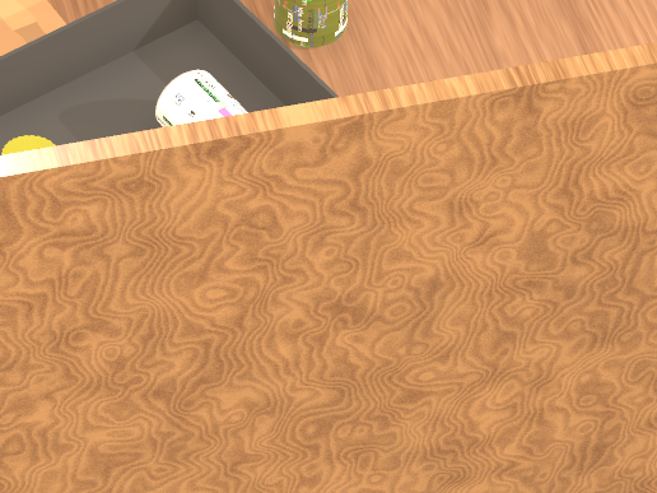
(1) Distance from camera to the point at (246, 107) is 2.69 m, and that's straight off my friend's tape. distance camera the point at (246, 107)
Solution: That's 2.69 m.
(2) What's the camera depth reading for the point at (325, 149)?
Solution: That's 1.98 m.
